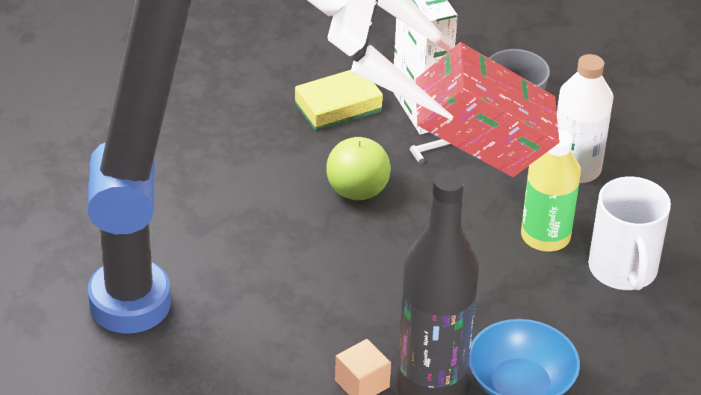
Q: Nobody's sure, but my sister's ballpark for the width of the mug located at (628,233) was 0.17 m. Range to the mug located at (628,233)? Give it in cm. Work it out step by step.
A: True span: about 7.8 cm
Edge pixels: (594, 227), (663, 239)
Span in the image = sqrt((663 - 594)^2 + (239 - 227)^2) = 70 px
Focal length: about 1850 px
Depth = focal length * true span / span in the image = 1850 * 7.8 / 70 = 206.1 cm
